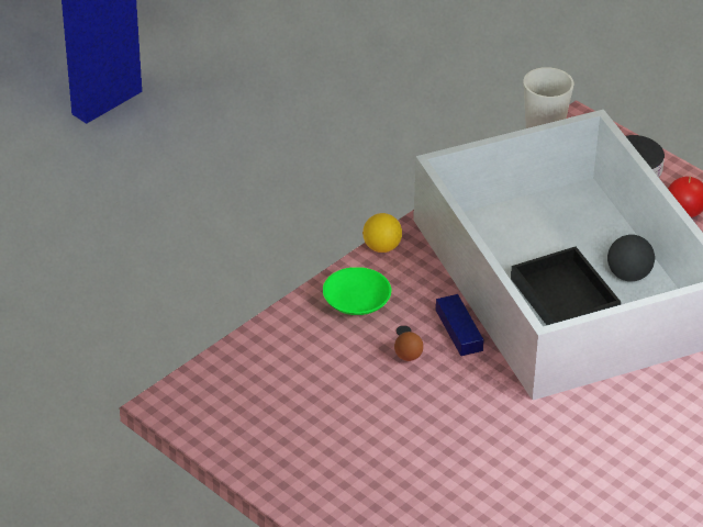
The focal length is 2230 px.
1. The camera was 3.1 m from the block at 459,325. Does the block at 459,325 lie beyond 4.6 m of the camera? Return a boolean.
false
